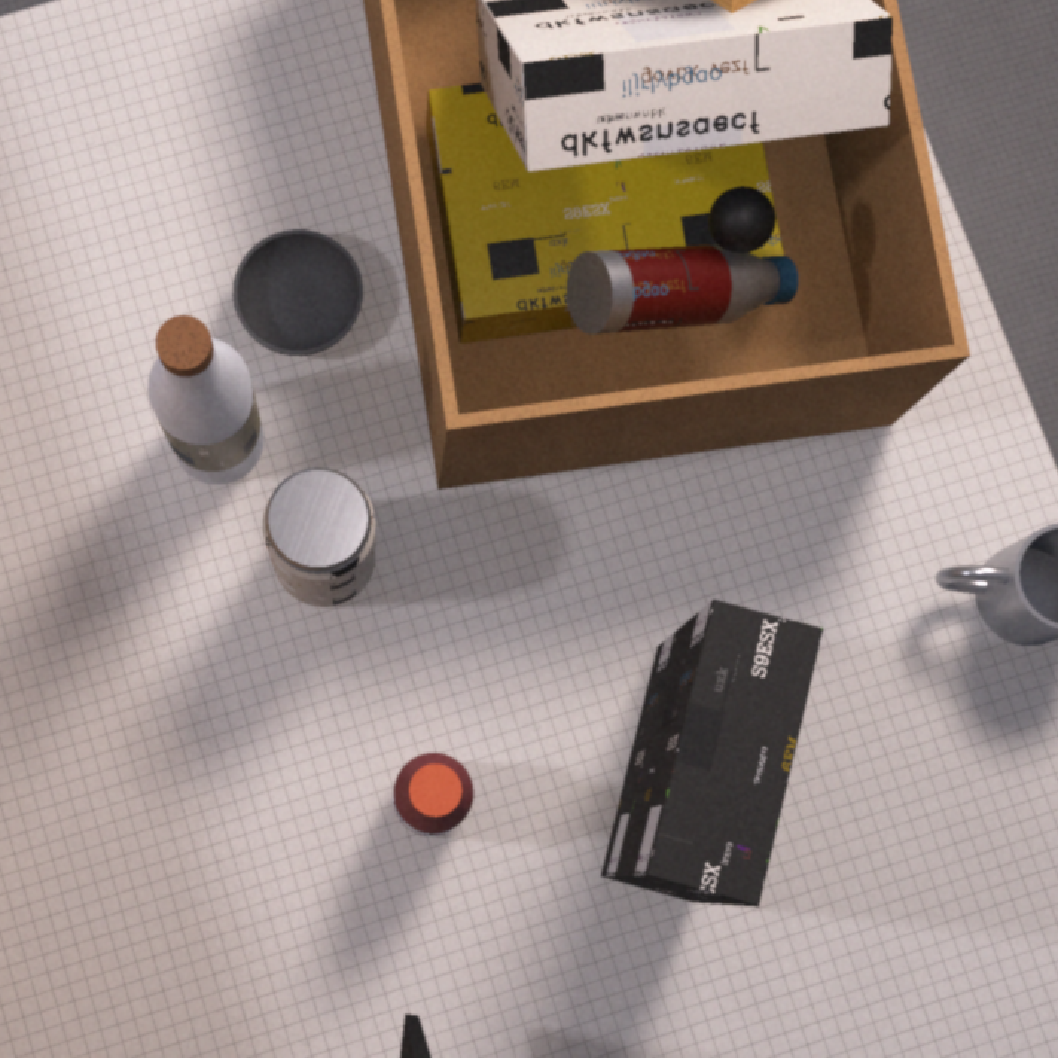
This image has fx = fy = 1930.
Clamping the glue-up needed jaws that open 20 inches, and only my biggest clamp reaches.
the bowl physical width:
3.3 inches
